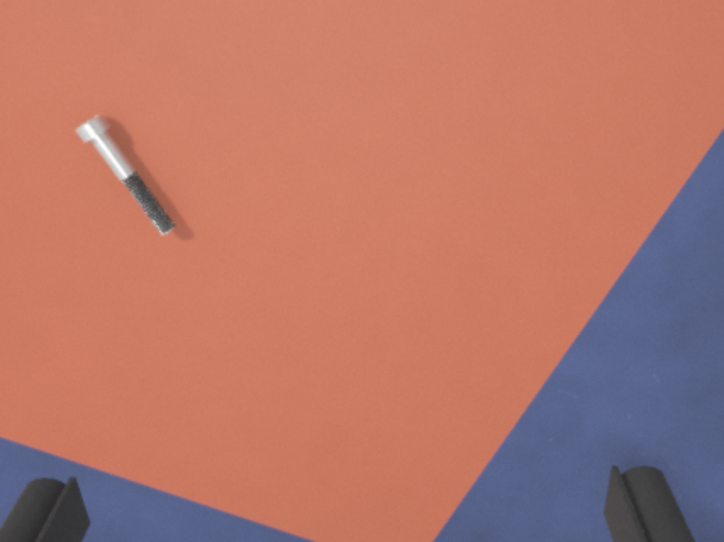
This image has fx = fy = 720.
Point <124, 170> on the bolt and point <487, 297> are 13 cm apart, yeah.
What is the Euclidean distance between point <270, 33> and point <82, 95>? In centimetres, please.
6.4 cm
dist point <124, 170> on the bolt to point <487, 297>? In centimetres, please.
13 cm
